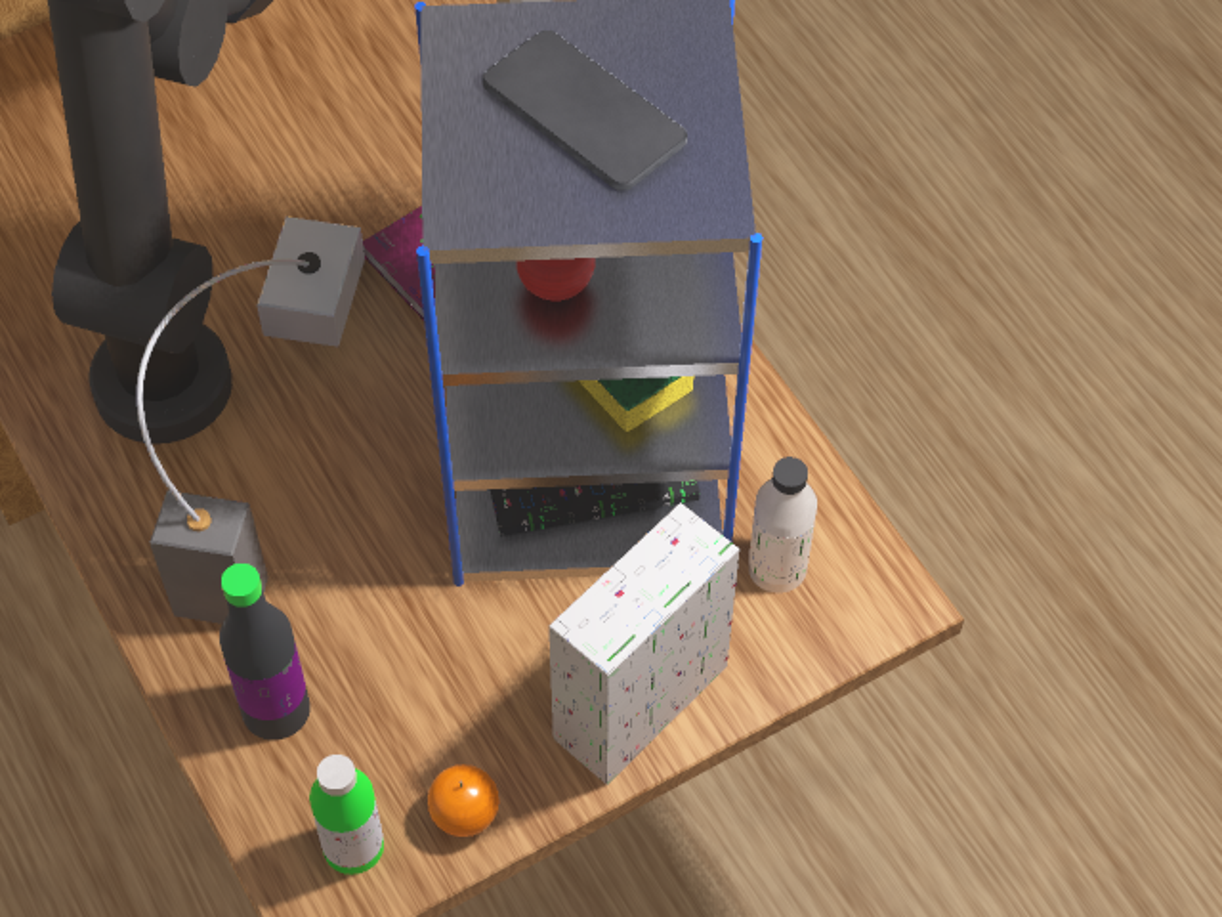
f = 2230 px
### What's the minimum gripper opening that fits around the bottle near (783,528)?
0.05 meters

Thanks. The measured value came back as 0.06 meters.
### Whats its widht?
0.06 meters

